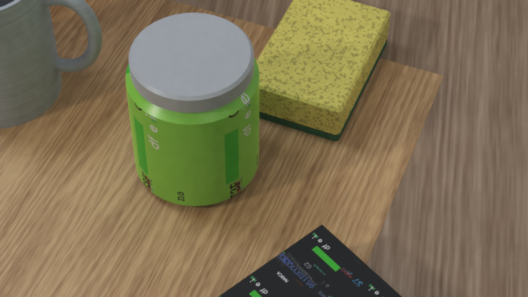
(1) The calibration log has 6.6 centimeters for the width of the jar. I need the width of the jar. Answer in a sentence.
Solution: That's given as 6.6 centimeters.
